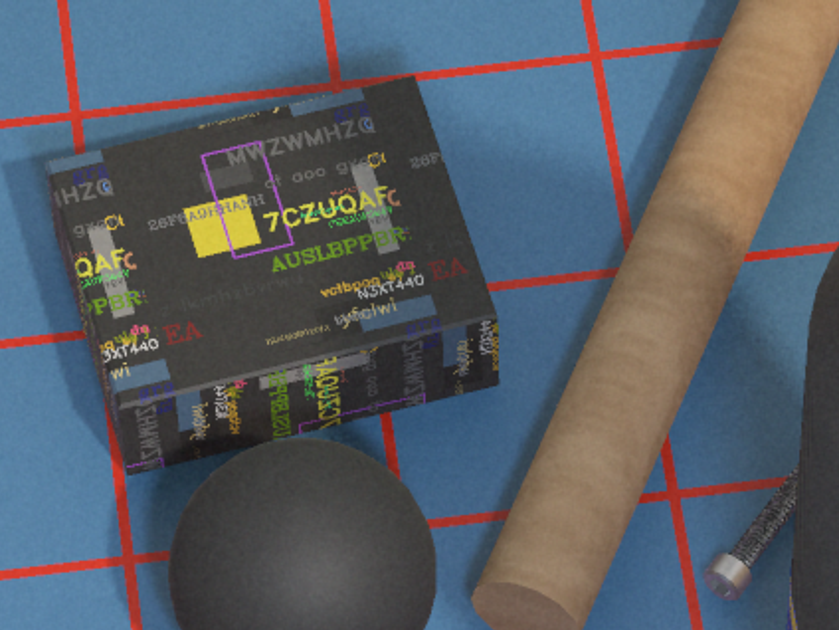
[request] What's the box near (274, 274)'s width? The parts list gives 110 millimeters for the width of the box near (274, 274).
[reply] 110 millimeters
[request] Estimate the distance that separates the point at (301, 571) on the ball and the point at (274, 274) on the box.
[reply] 120 millimeters
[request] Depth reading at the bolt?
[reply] 1487 millimeters
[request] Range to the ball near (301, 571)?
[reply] 1415 millimeters
